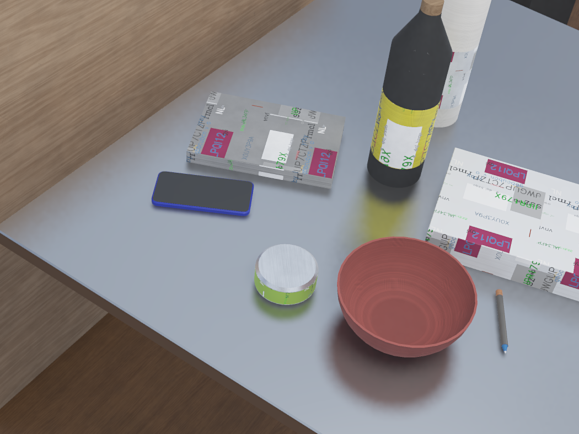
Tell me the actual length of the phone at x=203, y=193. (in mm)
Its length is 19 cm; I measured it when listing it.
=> The longest visible dimension of the phone at x=203, y=193 is 190 mm.
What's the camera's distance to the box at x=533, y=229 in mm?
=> The box at x=533, y=229 sits 1684 mm from the camera.
